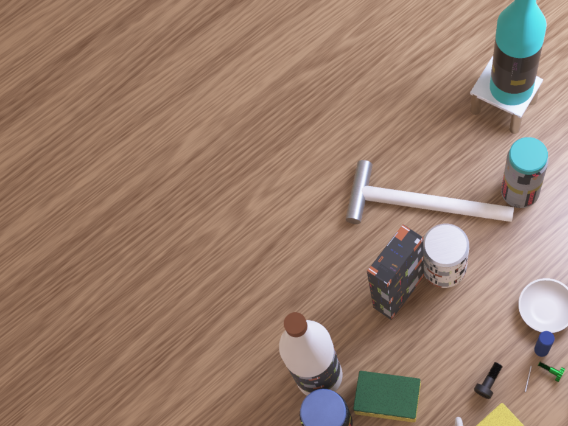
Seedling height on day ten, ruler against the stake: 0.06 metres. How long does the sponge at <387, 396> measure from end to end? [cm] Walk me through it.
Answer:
Depth ≈ 147.5 cm
Edge pixels: (356, 392), (418, 400)
Size in the image = √((418 − 356)² + (400 − 392)²) = 63 px
Focal length ≈ 940 px
True size = depth × size in the image ÷ focal length = 147.5 × 63 ÷ 940 = 9.9 cm
